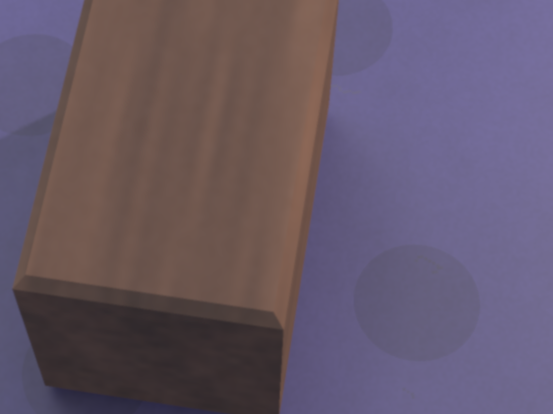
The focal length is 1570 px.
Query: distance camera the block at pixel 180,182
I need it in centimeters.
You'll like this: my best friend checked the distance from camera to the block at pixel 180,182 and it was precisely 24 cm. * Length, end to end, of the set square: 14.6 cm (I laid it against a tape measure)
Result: 24 cm
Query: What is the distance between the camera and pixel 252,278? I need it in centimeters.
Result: 23.3 cm
